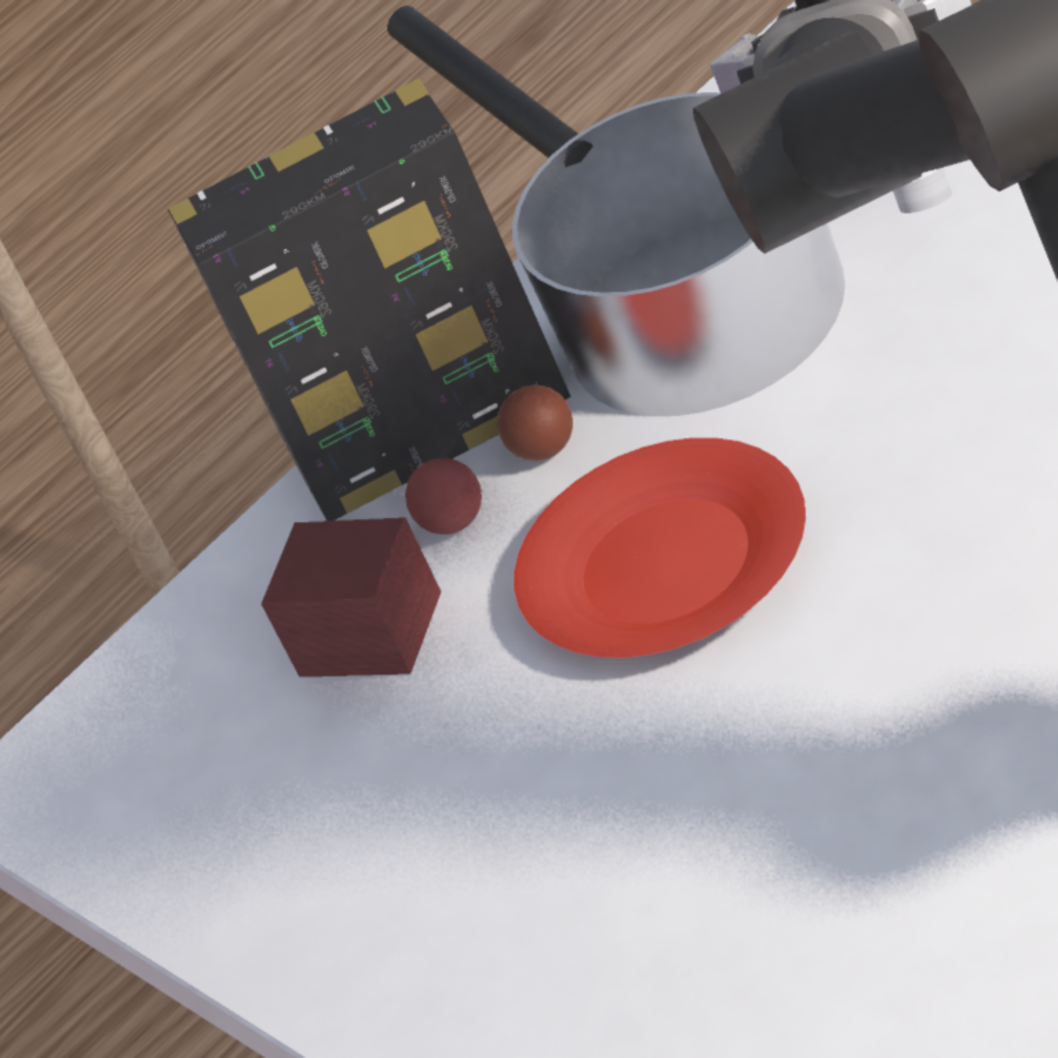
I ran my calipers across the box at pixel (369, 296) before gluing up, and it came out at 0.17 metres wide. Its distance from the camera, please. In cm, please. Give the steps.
Actual size = 17.0 cm (given)
Edge pixels: (245, 365), (500, 237)
Apparent size = √((500 - 245)² + (365 - 237)²) = 285 px
Focal length ≈ 4300 px
Distance = focal length · actual size / apparent size = 4300 · 17.0 / 285 = 256.5 cm
